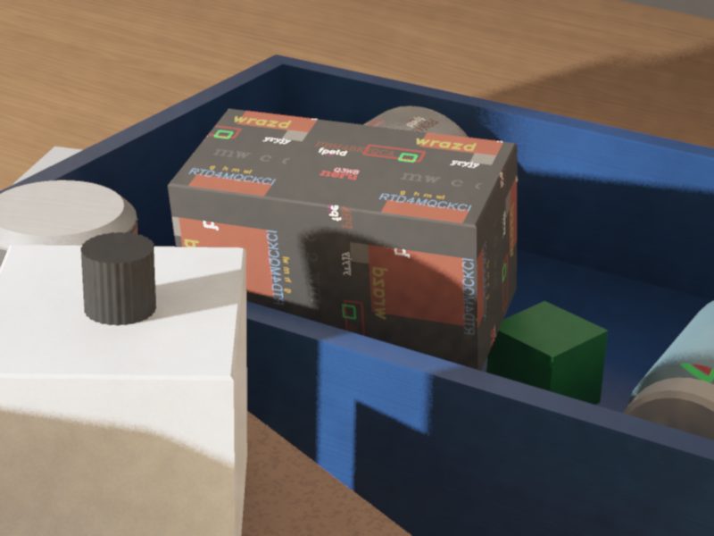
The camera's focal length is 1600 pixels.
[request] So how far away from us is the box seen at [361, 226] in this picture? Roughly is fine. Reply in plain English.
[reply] I'd estimate 61 cm.
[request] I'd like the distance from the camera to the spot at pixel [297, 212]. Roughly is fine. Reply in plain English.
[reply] The spot at pixel [297, 212] sits about 62 cm away.
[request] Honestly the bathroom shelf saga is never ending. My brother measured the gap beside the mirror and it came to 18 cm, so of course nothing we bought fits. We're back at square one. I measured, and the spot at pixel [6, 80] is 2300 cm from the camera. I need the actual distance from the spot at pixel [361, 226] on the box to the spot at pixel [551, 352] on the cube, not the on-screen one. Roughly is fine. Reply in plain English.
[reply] The distance is about 10 cm.
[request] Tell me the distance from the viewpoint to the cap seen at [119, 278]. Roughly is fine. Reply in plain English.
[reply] About 41 cm from the camera.
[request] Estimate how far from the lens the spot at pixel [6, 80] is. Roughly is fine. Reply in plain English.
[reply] I think there's been a mix-up: it looks like 103 cm, not 2300 cm.
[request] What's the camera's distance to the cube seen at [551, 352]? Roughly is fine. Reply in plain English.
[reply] 65 cm or so.
